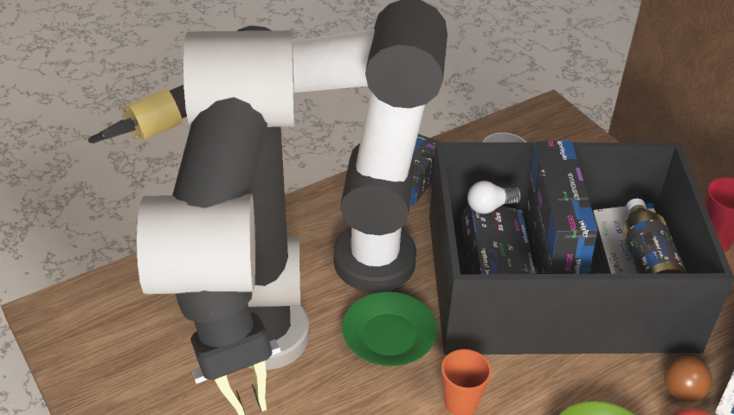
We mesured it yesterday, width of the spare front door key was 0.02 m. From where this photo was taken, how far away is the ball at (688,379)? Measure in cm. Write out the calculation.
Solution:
Actual size ≈ 6.4 cm
Edges: (665, 379), (711, 379)
Size in the image = 711 - 665 = 46 px
Focal length ≈ 990 px
Depth = focal length * actual size / size in the image = 990 * 6.4 / 46 = 137.7 cm
